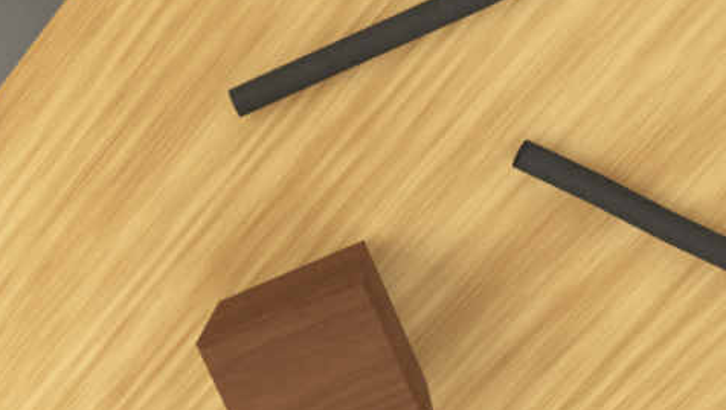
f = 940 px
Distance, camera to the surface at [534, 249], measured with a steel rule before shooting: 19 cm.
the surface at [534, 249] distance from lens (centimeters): 19
